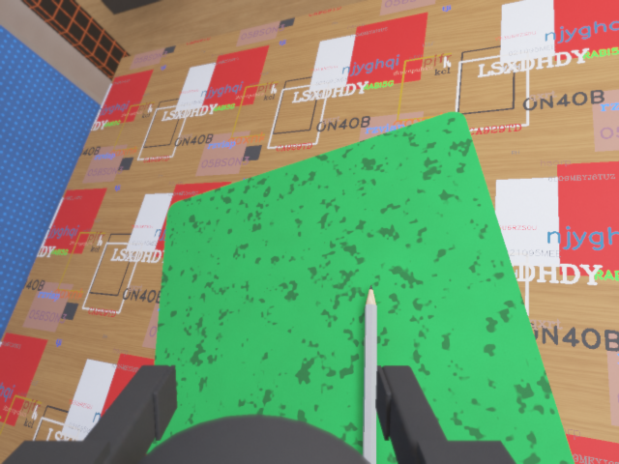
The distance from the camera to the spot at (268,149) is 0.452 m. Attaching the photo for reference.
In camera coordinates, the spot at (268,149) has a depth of 0.452 m.
